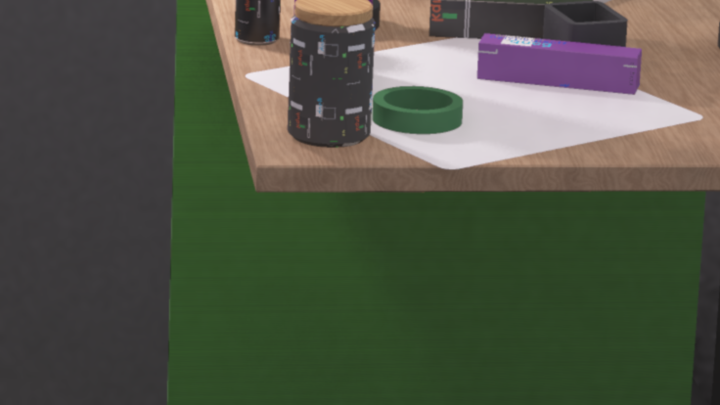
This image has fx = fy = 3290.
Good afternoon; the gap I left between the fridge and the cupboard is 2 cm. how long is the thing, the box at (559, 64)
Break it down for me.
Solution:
Depth ≈ 372.9 cm
Edges: (477, 55), (640, 72)
Apparent span = √((640 − 477)² + (72 − 55)²) = 164 px
Real span = depth × apparent span / focal length = 372.9 × 164 / 3290 = 18.6 cm
